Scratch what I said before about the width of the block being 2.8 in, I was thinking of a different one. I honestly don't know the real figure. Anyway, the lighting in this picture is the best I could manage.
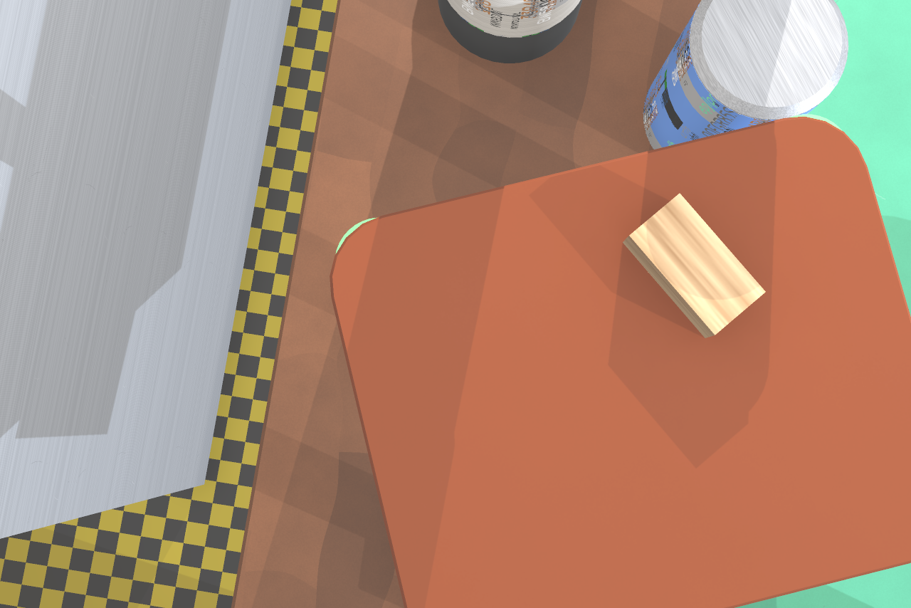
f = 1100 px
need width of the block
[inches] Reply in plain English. The block measures 0.9 in across.
